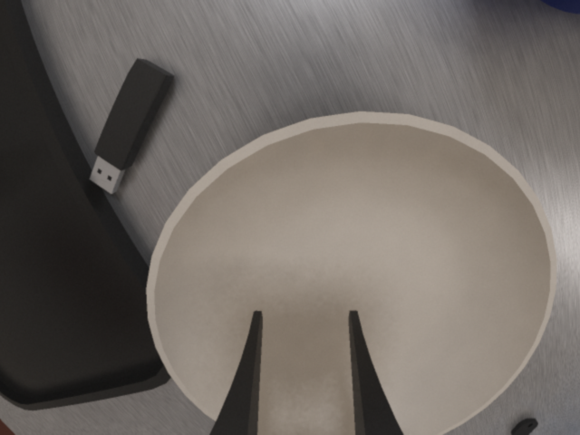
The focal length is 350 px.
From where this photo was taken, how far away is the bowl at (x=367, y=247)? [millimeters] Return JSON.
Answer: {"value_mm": 130}
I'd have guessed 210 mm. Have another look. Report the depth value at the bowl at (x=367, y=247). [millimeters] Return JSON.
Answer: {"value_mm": 130}
